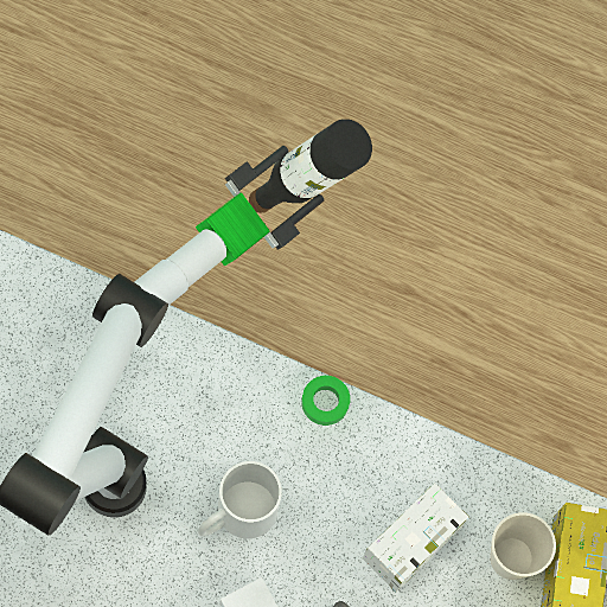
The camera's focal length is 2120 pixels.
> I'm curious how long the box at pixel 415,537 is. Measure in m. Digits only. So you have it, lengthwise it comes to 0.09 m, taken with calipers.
0.09
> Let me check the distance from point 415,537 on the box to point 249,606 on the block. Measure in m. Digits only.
0.15
